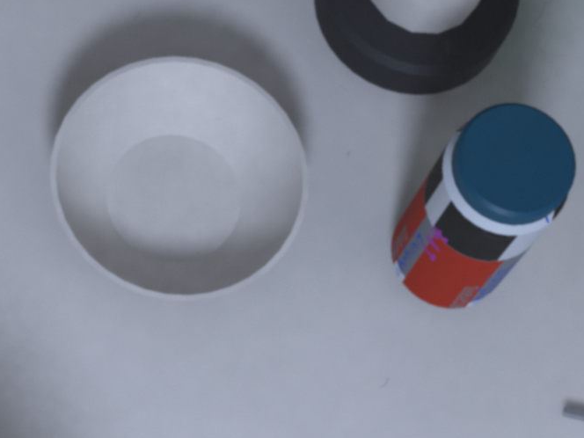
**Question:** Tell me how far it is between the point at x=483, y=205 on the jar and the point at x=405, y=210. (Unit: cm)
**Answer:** 12.1

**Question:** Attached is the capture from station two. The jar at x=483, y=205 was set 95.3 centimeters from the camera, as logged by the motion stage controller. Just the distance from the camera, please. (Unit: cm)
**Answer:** 95.3

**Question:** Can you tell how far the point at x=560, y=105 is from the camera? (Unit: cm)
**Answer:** 113.8

